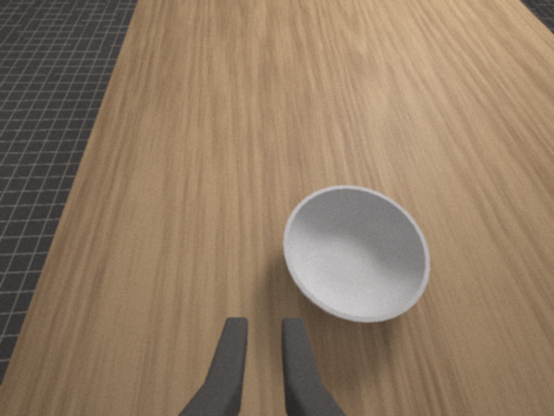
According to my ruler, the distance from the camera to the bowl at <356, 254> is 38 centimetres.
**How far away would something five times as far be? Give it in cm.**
190 centimetres

